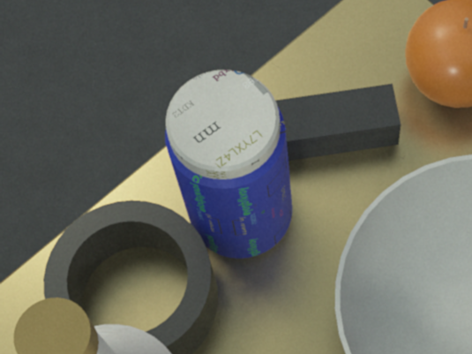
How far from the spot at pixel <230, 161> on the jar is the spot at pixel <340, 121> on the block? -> About 15.3 cm.
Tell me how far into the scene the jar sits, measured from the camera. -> Around 65.4 cm.
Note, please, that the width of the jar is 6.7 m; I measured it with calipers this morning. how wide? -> I think there's been a mix-up: it looks like 6.7 cm, not 6.7 m.
